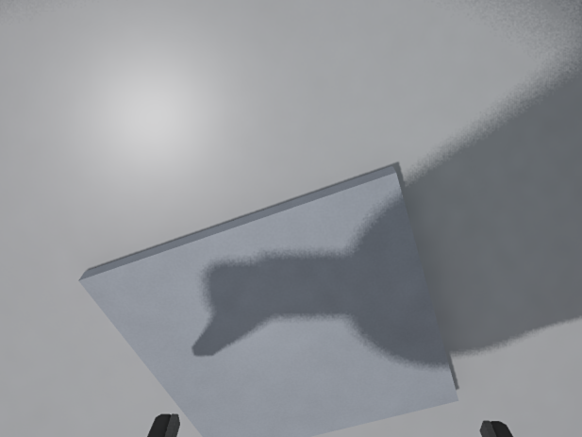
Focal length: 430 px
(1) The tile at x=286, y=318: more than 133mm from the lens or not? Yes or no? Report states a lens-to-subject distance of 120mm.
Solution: No.
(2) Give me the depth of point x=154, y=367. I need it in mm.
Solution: 129mm.
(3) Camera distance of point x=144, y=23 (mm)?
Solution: 87mm.
